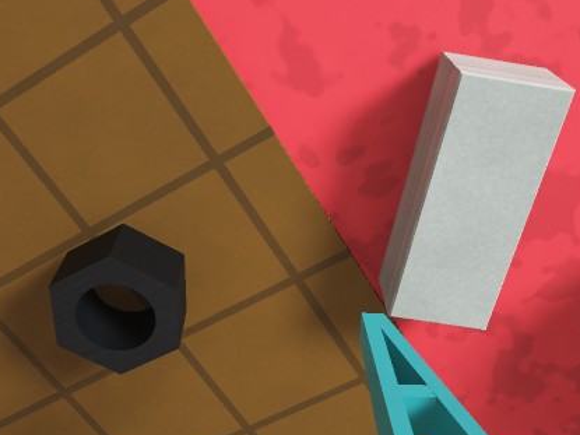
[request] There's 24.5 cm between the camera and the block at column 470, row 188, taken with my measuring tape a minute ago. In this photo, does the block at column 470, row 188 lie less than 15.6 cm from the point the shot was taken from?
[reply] No
